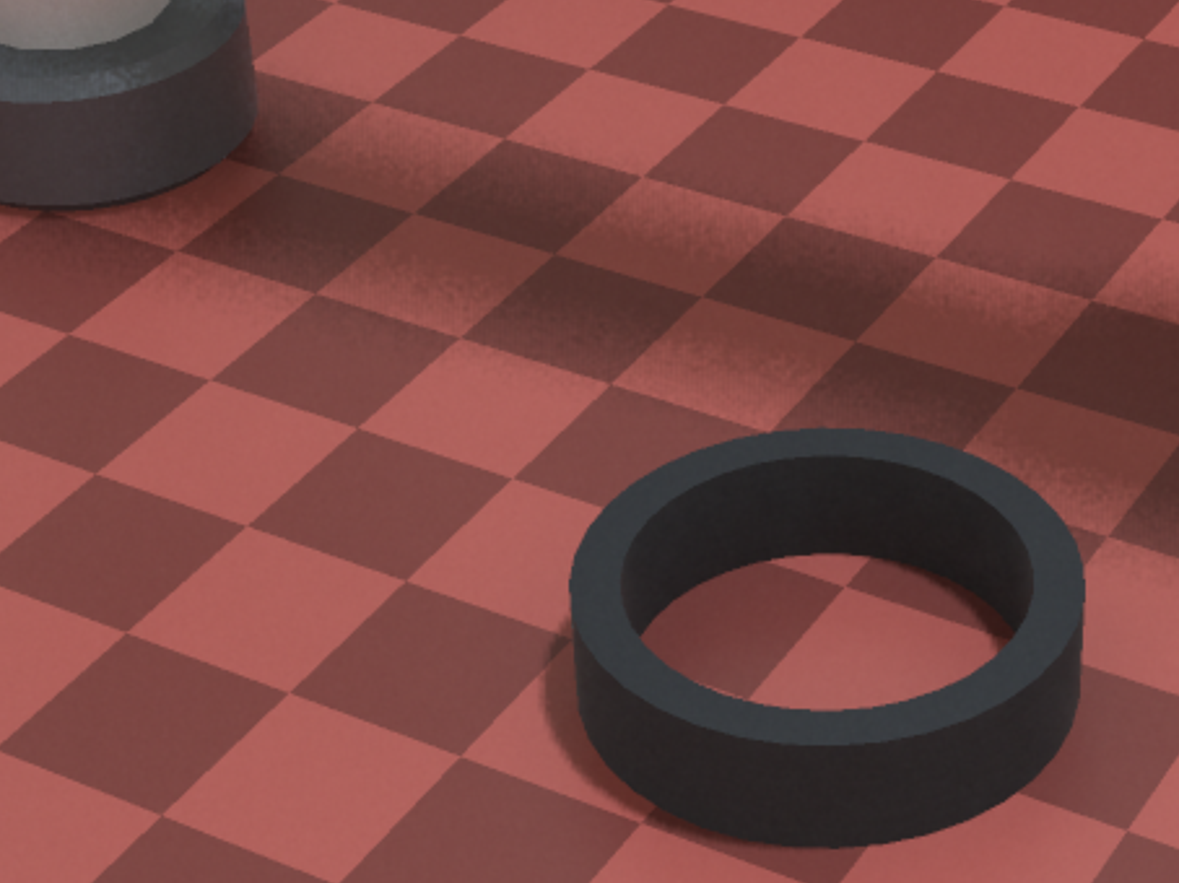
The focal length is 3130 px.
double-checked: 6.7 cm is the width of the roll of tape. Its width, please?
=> The answer is 6.7 cm.
